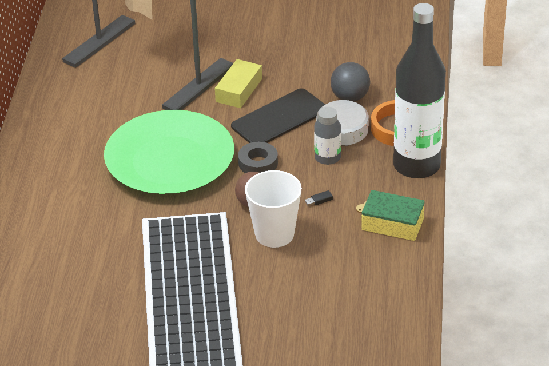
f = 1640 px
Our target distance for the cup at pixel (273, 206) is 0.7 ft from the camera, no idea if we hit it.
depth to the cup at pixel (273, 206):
7.9 ft
